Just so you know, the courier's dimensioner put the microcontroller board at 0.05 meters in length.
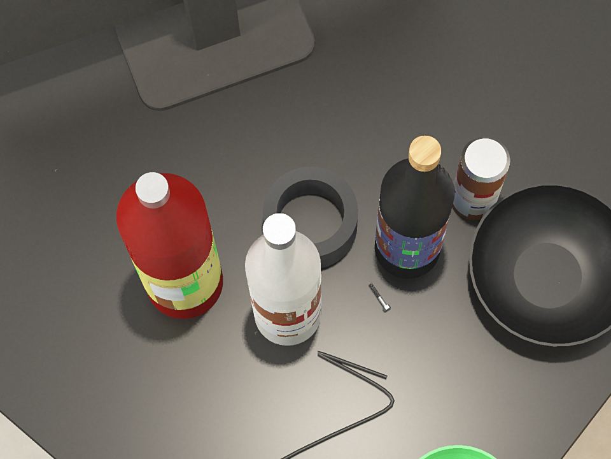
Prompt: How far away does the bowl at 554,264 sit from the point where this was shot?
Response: around 1.57 meters

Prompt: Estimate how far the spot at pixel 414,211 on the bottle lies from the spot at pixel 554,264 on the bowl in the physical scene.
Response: around 0.27 meters

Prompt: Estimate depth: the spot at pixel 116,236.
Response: around 1.59 meters

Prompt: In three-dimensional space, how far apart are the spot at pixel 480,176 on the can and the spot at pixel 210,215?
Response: around 0.33 meters

